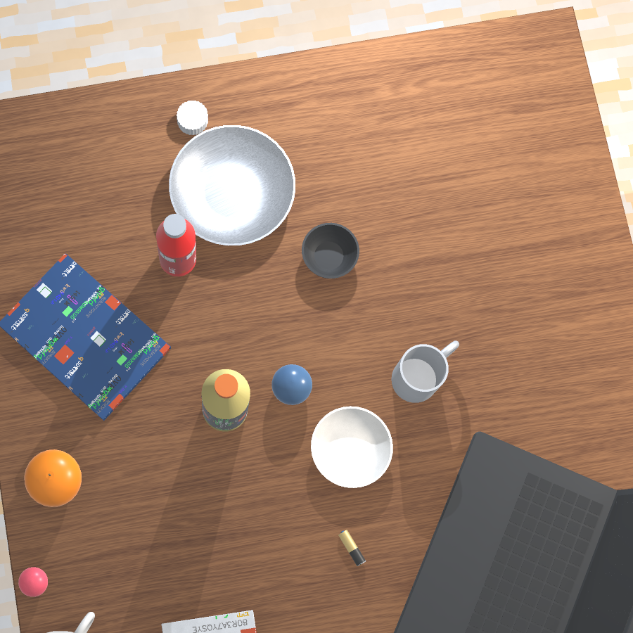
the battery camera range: 1.89 m
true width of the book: 0.14 m
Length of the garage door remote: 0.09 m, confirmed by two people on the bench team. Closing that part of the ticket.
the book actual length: 0.21 m
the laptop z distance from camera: 1.89 m
